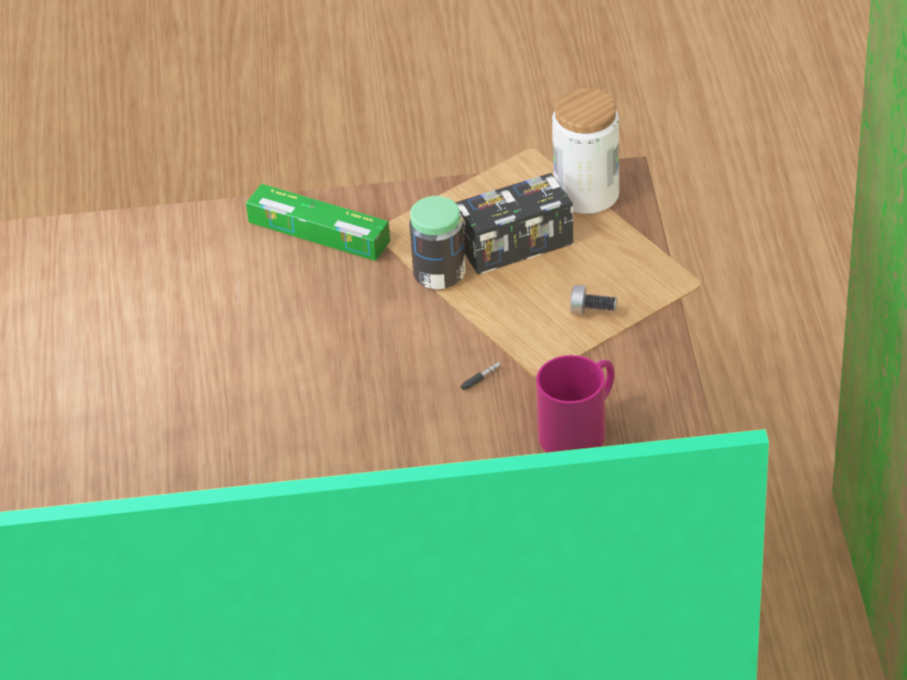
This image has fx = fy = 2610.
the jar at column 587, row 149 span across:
0.3 ft.
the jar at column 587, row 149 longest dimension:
0.5 ft.
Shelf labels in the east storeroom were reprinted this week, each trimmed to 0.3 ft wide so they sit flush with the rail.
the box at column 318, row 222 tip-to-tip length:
0.7 ft.
